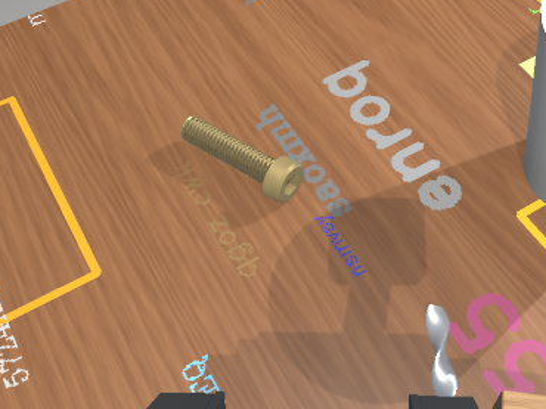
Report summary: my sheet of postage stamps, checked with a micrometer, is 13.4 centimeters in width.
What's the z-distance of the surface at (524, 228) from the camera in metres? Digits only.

0.257

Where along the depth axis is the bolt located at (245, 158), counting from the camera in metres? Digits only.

0.278

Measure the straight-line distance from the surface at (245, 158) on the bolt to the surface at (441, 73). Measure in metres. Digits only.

0.109

